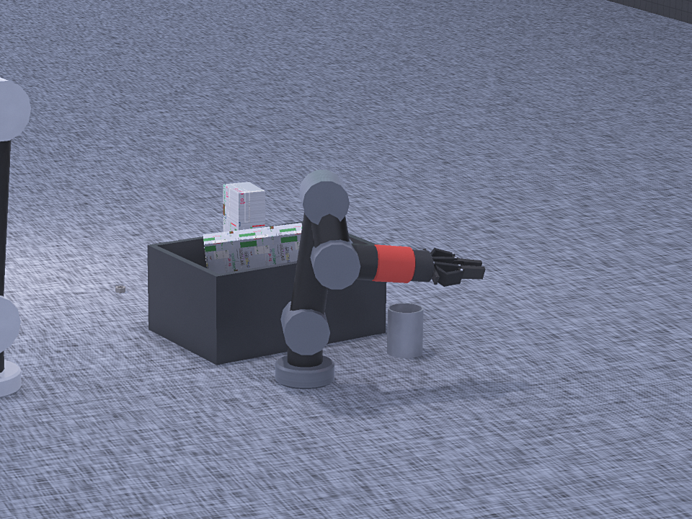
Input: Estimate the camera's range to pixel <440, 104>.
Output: 6.31 meters
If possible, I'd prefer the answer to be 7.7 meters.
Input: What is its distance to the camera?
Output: 6.31 meters
